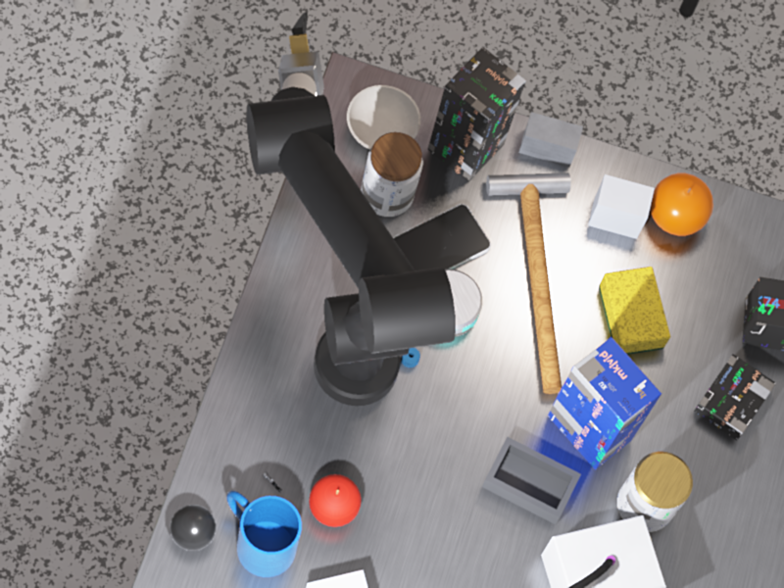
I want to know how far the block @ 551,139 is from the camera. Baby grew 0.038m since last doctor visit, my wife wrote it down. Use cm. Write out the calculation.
Physical size: about 7.4 cm
Endpoints: (524, 132), (578, 147)
Size in pixels = sqrt((578 - 524)^2 + (147 - 132)^2) = 56 px
Focal length: about 2210 px
Depth = focal length * physical size / size in pixels = 2210 * 7.4 / 56 = 292.0 cm
